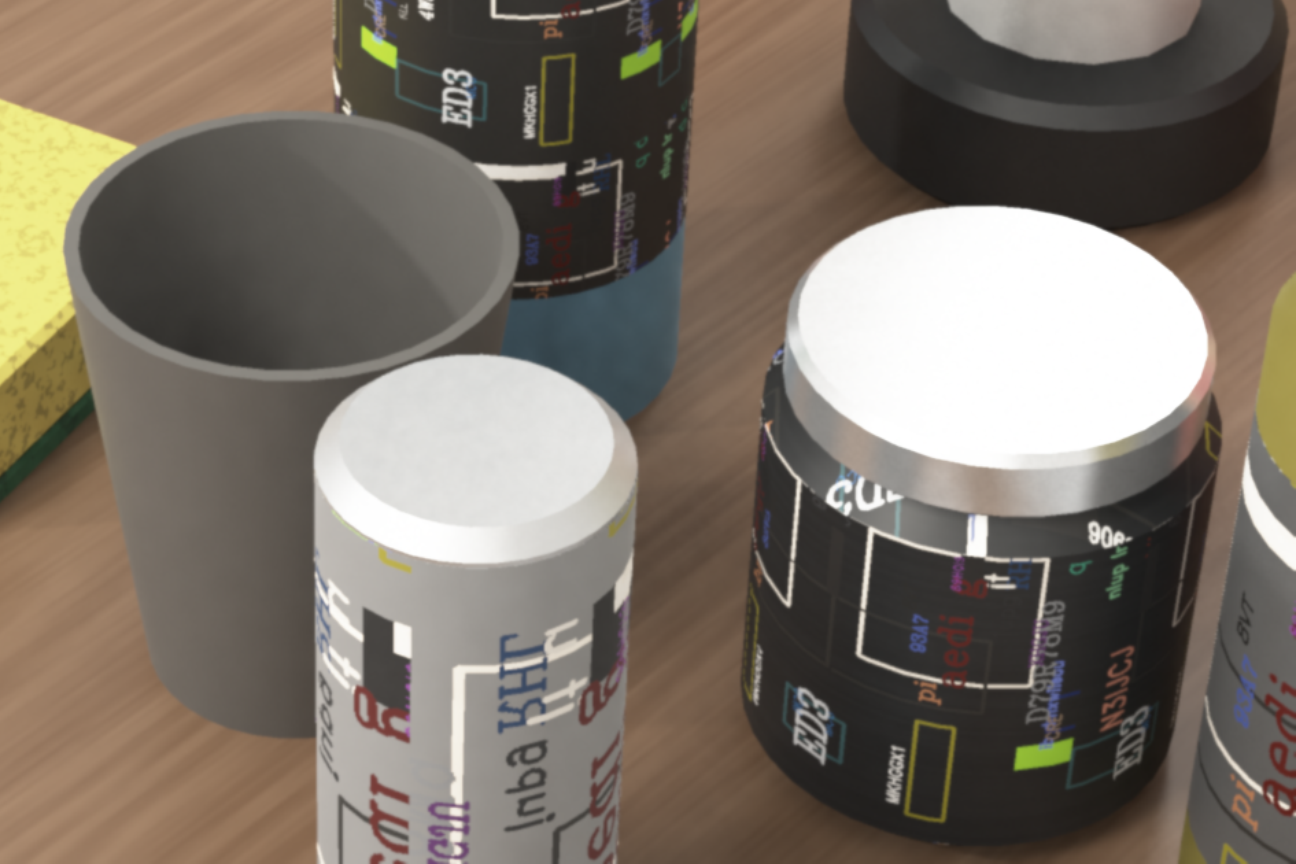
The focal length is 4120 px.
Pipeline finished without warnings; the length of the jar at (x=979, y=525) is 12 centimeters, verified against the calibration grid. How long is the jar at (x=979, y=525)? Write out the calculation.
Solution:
Real span: about 12.0 cm (as stated)
So the length is 12.0 cm.
